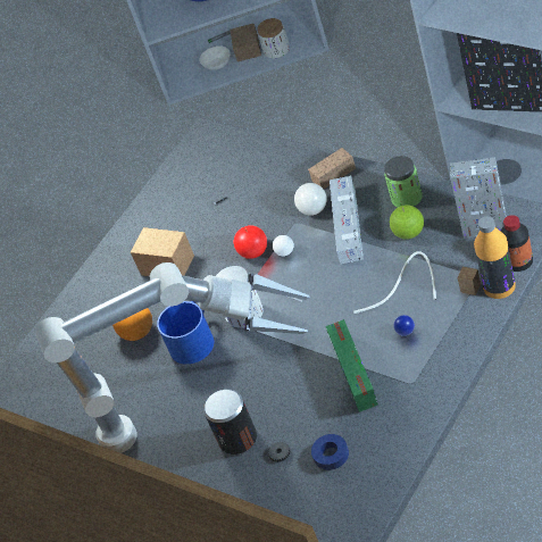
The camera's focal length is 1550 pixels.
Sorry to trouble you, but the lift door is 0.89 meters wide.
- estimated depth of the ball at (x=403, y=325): 2.93 meters.
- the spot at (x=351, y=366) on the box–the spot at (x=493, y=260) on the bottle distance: 0.33 meters.
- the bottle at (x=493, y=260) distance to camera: 2.89 meters.
